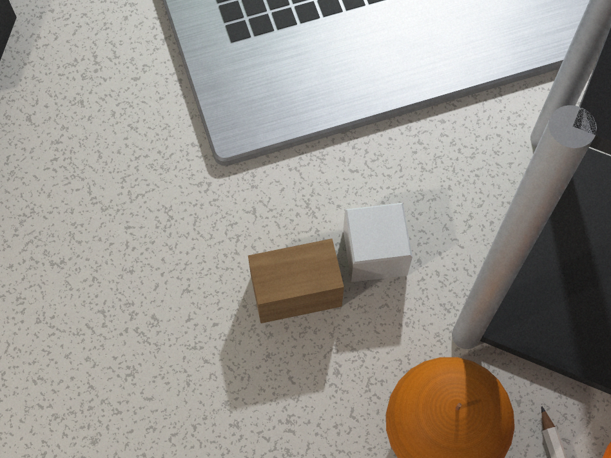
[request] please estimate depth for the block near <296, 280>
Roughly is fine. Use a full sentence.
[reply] The distance between the lens and the block near <296, 280> is 73 centimeters.
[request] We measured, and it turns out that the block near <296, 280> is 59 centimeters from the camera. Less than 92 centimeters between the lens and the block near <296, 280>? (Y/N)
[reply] Y.
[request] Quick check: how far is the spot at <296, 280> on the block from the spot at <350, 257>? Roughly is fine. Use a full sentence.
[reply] A string stretched from the spot at <296, 280> on the block to the spot at <350, 257> would measure 4 centimeters.
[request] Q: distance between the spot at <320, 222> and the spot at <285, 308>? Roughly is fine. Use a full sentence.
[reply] A string stretched from the spot at <320, 222> to the spot at <285, 308> would measure 7 centimeters.
